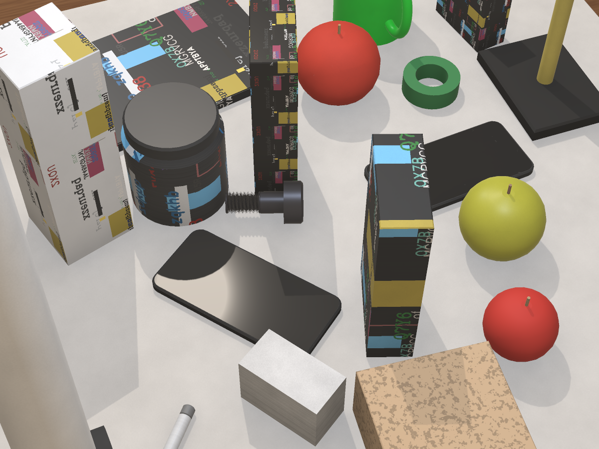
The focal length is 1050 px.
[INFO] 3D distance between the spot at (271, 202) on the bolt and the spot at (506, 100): 272mm
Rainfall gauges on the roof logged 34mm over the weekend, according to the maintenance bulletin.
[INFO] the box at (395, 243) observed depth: 731mm
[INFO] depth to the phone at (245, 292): 878mm
